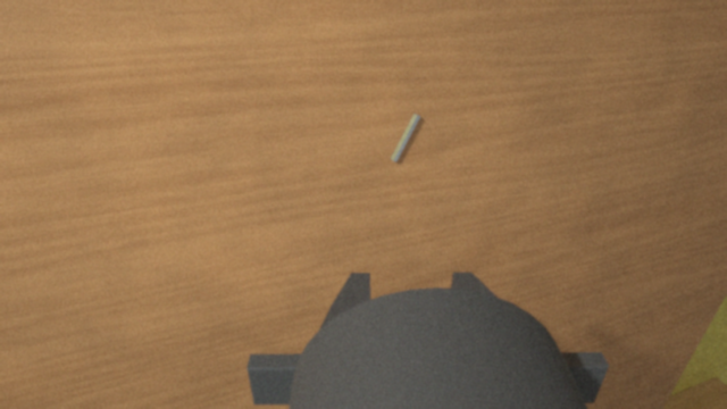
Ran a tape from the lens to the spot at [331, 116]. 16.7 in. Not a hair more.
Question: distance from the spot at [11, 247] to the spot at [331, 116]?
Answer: I get 11.3 in.

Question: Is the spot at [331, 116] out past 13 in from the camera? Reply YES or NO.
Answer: YES.

